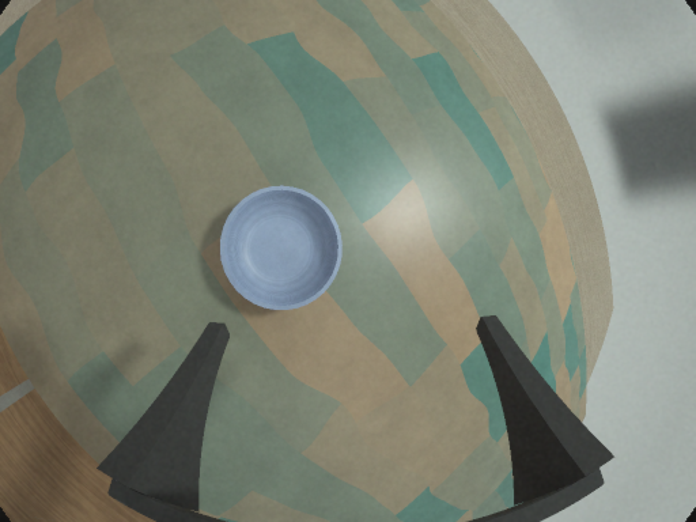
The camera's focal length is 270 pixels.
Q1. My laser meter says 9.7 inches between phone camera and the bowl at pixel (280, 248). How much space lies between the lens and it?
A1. 9.7 inches

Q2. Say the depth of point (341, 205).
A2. Around 10.9 inches

